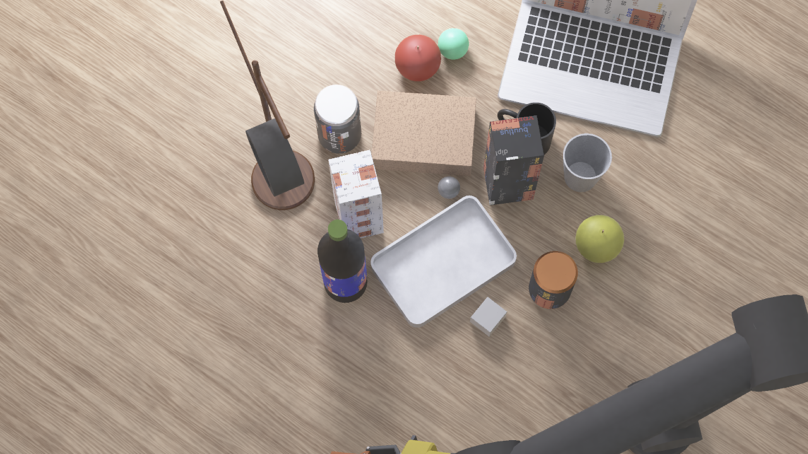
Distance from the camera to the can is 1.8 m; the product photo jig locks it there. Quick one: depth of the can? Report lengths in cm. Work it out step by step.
Depth ≈ 180.0 cm (from the question)
Answer: 180.0 cm
